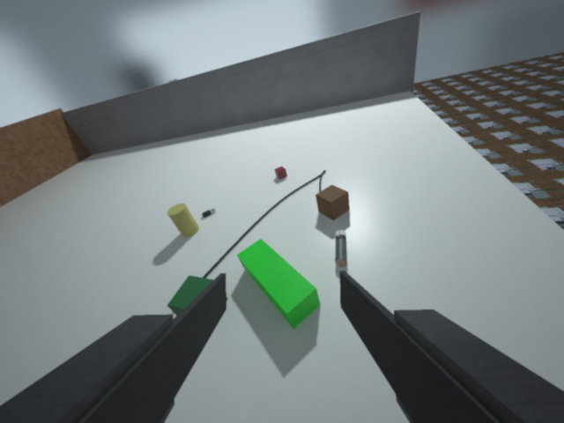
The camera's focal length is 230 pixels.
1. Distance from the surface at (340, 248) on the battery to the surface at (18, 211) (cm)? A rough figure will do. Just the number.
129
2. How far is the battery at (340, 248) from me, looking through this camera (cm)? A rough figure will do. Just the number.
37
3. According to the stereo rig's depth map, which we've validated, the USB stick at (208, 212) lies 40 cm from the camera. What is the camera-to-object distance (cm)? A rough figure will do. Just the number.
40
